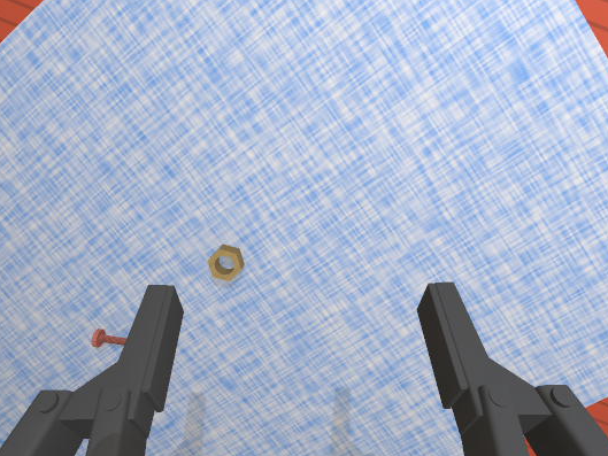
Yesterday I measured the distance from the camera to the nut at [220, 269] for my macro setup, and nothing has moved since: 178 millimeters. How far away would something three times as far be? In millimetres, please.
534 millimeters
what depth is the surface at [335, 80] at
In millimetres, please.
About 157 millimeters
